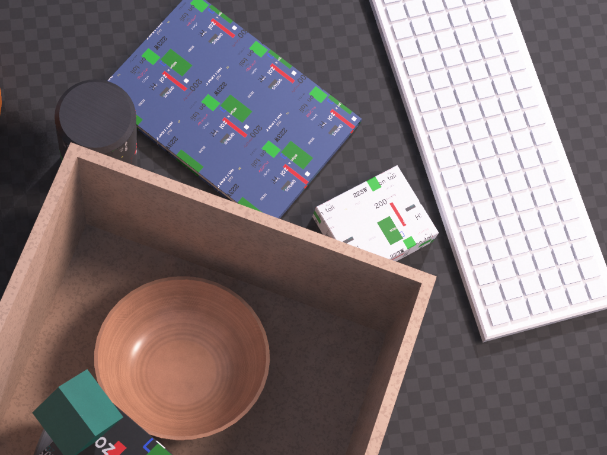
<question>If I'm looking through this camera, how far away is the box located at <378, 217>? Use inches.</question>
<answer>It's roughly 47.9 in from the lens.</answer>
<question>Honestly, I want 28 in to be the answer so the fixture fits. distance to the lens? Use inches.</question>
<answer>47.9 in or so.</answer>
